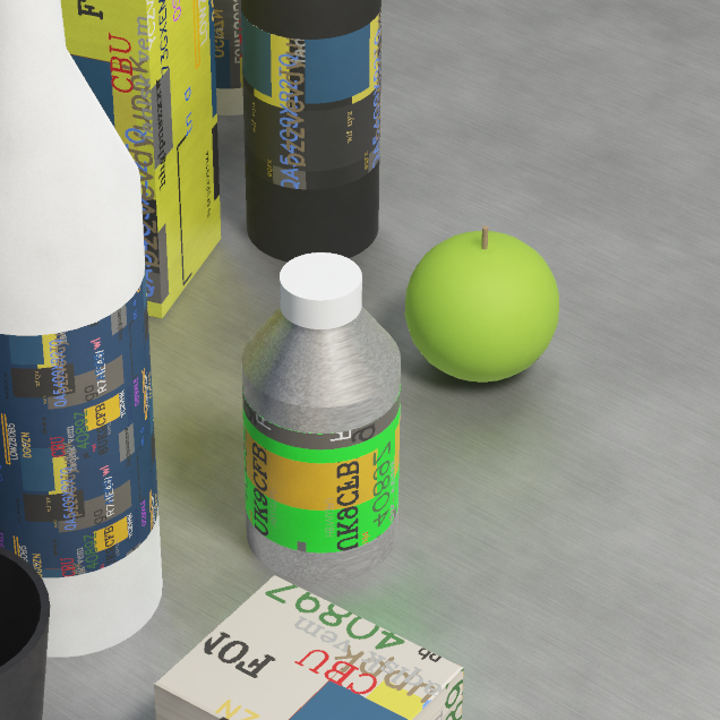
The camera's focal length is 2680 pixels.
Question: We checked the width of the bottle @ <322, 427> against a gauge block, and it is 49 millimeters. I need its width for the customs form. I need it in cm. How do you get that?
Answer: Actual size: about 4.9 cm (as stated)
There's nothing to calculate: the width is 4.9 cm.
